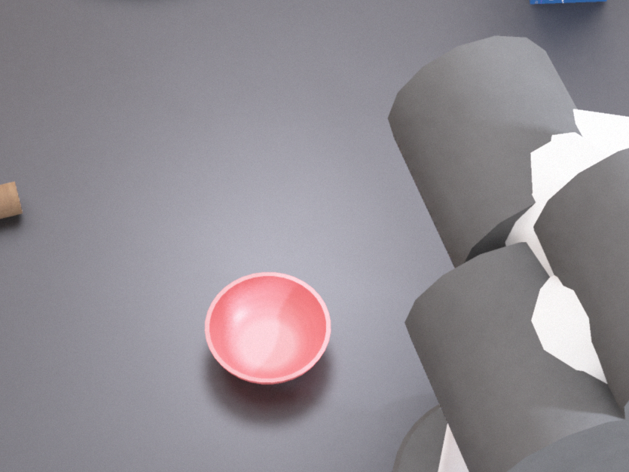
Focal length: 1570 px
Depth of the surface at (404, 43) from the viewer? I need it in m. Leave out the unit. 1.279
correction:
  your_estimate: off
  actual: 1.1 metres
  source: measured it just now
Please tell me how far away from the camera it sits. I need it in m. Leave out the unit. 1.1
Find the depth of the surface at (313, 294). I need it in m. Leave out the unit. 0.962
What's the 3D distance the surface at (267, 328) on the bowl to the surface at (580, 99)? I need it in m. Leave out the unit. 0.279
